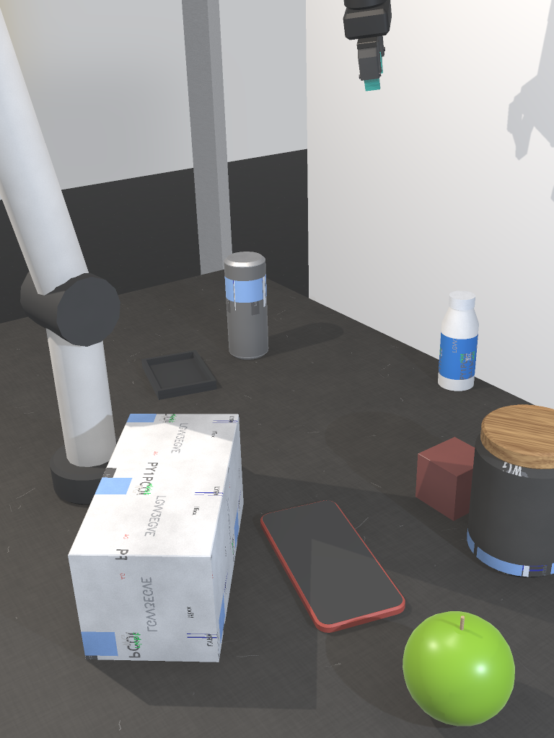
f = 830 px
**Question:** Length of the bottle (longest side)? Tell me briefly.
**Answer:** 12 cm, roughly.

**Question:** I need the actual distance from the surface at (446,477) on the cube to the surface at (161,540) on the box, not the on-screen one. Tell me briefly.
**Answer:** ~29 cm

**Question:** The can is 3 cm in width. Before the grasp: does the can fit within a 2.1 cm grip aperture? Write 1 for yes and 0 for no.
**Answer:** 0

